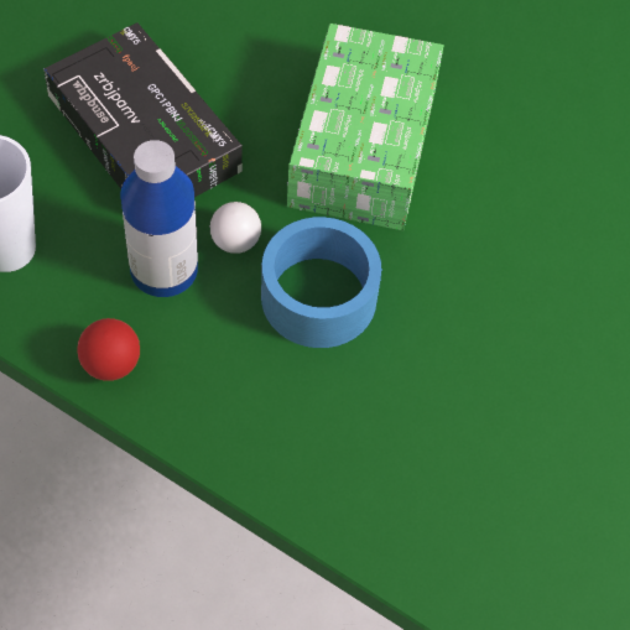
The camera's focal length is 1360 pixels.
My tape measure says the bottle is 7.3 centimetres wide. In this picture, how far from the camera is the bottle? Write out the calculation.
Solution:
Actual size ~ 7.3 cm, as given
Endpoints: (124, 220), (194, 216)
Size in pixels = sqrt((194 - 124)**2 + (220 - 216)**2) = 70 px
Distance = focal length * actual size / size in pixels = 1360 * 7.3 / 70 = 141.8 cm
